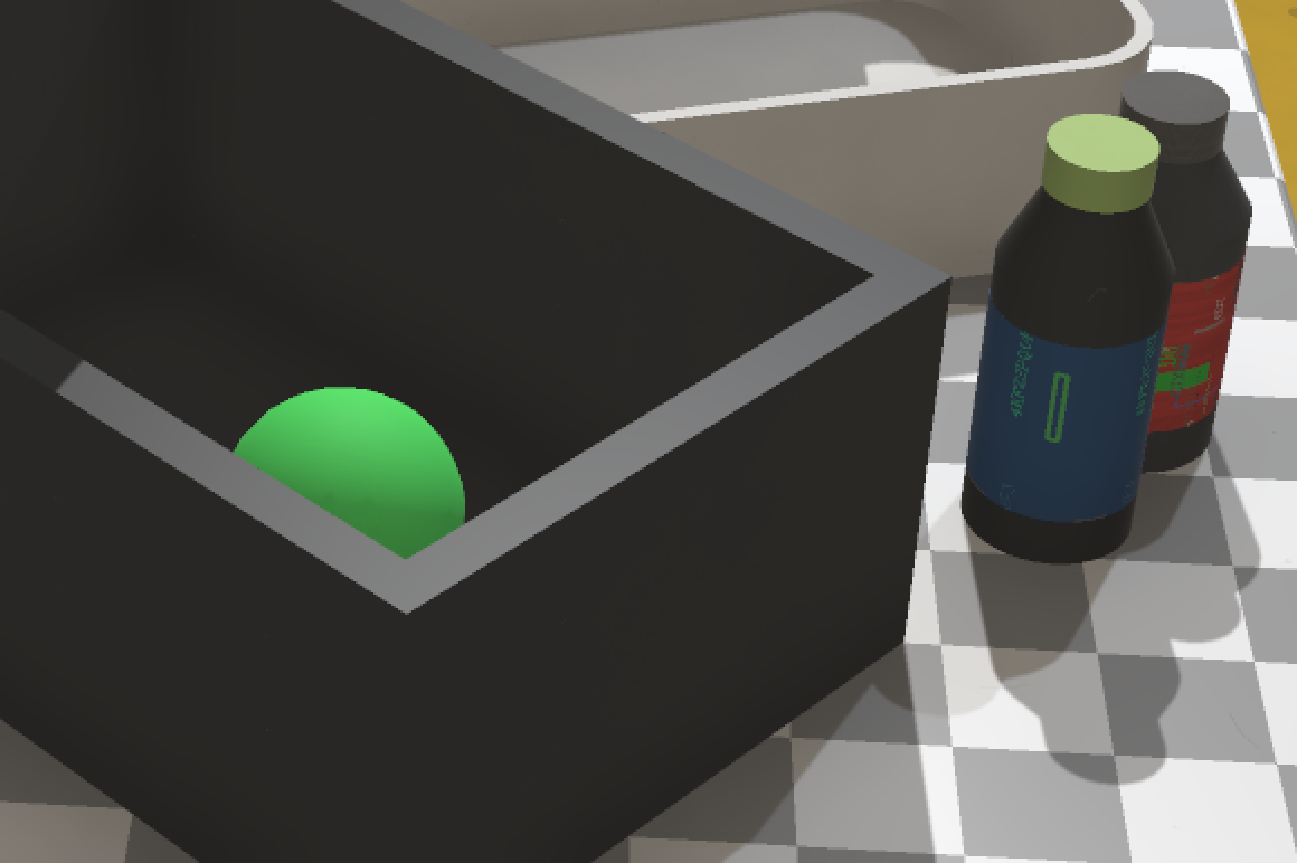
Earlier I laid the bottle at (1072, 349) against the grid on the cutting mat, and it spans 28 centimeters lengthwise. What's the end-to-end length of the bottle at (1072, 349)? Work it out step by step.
Physical size = 28.0 cm, as given
Answer: 28.0 cm
